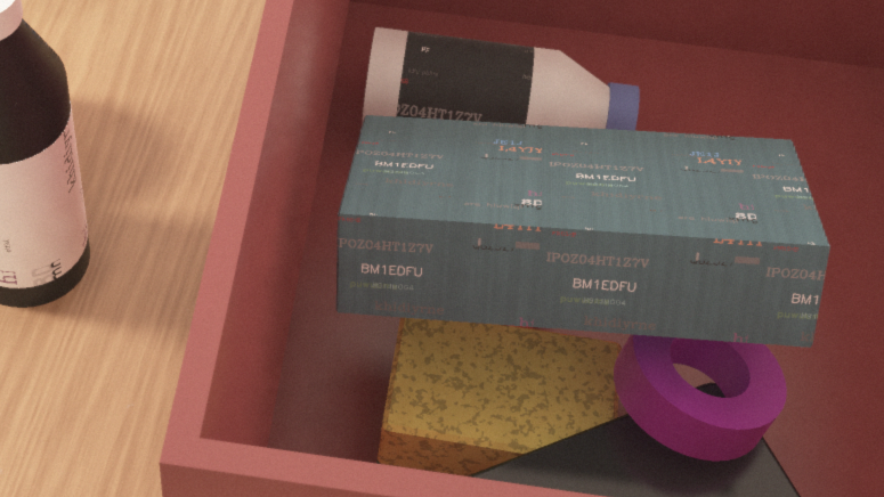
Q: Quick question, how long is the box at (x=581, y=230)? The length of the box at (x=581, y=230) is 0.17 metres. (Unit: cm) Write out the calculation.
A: Actual size ≈ 17.0 cm (from the question)
There's nothing to calculate: the length is 17.0 cm.
